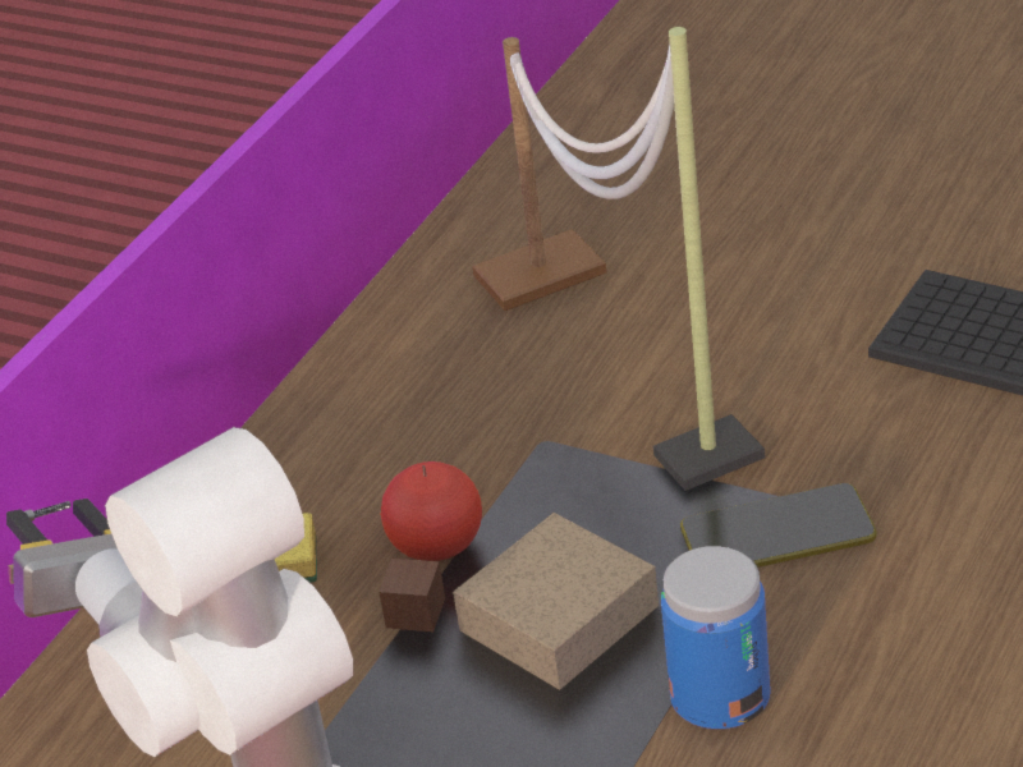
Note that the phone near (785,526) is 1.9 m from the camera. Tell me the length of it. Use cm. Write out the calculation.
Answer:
Distance from the camera: about 190.0 cm (from the question)
Endpoints: (688, 549), (866, 511)
Size in pixels = sqrt((866 - 688)^2 + (549 - 511)^2) = 182 px
Focal length: about 2320 px
Real size = distance from the camera * size in pixels / focal length = 190.0 * 182 / 2320 = 14.9 cm
